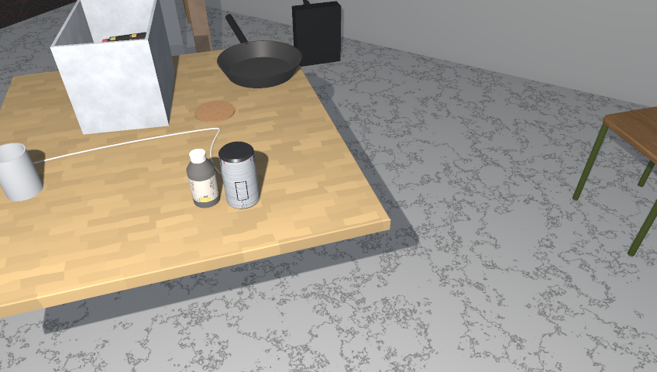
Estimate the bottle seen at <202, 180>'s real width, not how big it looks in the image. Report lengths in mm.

About 52 millimetres

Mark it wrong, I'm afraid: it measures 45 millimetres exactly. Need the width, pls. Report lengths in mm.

45 millimetres

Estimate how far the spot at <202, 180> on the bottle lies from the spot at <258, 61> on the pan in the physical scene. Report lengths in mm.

About 561 millimetres

